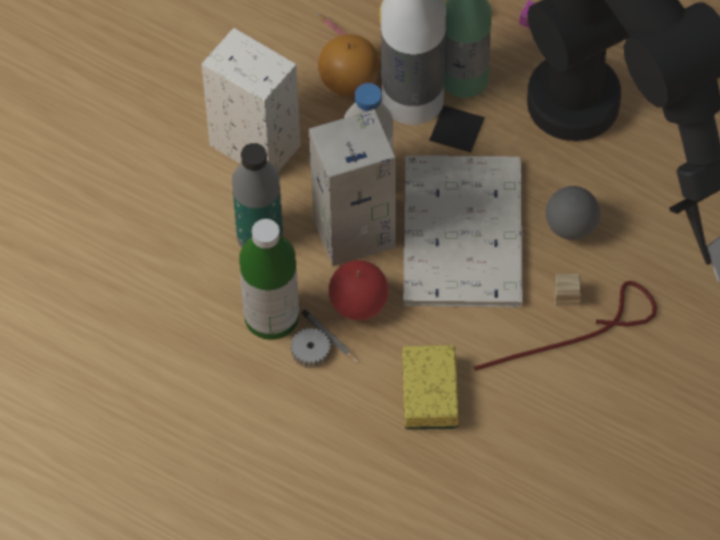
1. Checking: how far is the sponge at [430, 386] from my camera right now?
11 feet
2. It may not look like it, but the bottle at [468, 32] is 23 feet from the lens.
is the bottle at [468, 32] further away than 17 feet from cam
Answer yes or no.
Yes
